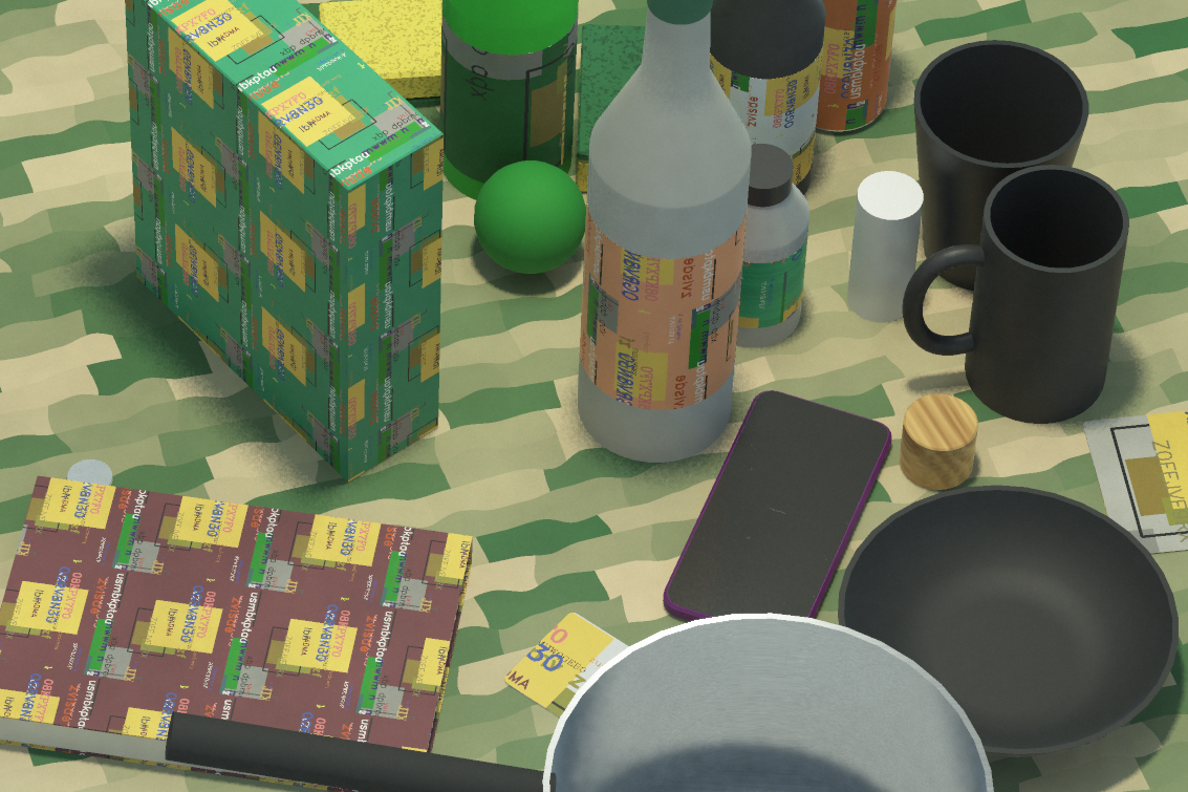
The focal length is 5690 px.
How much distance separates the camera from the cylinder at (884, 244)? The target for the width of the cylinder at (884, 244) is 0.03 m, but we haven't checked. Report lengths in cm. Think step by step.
Real span ≈ 3.2 cm
Edge pixels: (852, 243), (916, 250)
Span in the image = √((916 − 852)² + (250 − 243)²) = 64 px
Distance = focal length × real span ÷ span in the image = 5690 × 3.2 ÷ 64 = 284.5 cm
